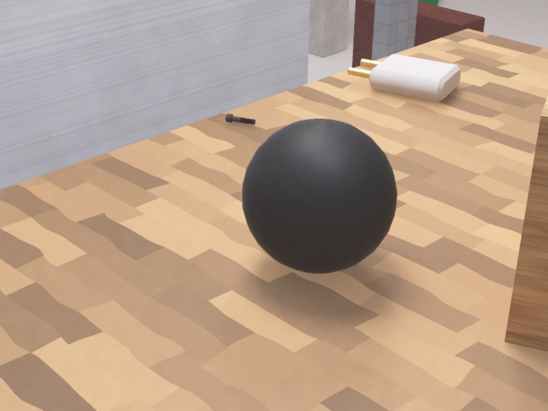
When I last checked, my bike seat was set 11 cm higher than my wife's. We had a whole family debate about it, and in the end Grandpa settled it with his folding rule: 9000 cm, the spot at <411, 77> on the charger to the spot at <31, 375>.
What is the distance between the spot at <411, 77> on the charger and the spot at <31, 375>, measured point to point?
About 30.5 cm, going by the photo. Is 9000 cm a typo?

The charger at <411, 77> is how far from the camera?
52 cm or so.

